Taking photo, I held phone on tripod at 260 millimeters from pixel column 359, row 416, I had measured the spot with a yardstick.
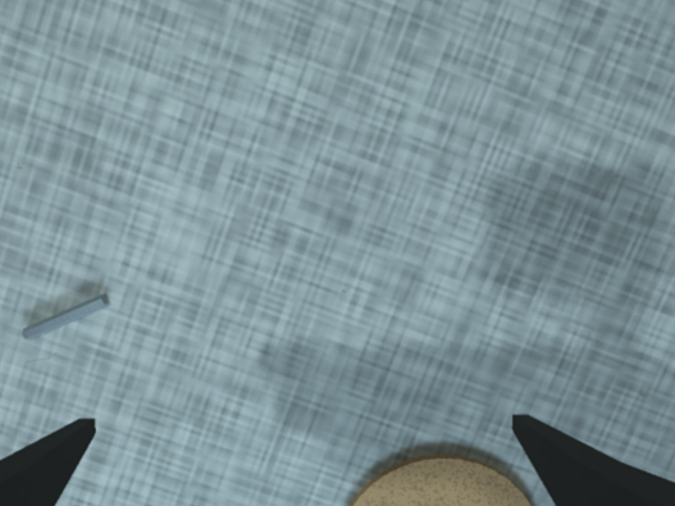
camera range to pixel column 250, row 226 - 241 millimeters
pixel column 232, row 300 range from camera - 246 millimeters
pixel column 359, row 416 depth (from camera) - 260 millimeters
